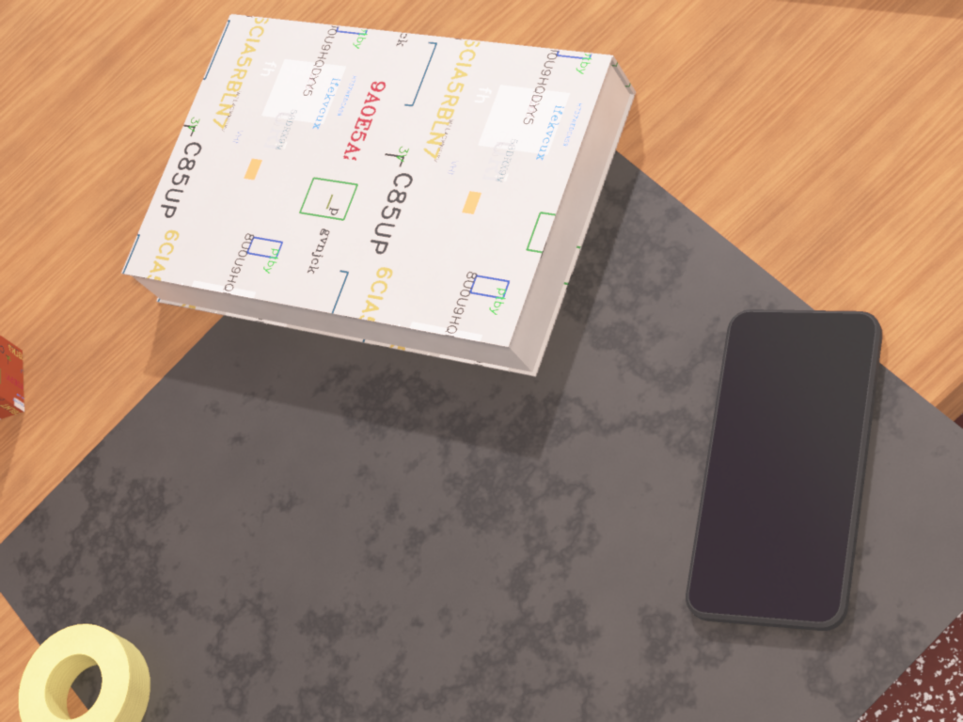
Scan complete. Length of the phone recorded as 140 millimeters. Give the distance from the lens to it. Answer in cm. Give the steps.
Actual size: about 14.0 cm (your figure)
Edge pixels: (763, 625), (803, 311)
Size in pixels = sqrt((803 - 763)^2 + (625 - 311)^2) = 317 px
Focal length: about 1980 px
Distance from the camera = focal length * actual size / size in pixels = 1980 * 14.0 / 317 = 87.4 cm
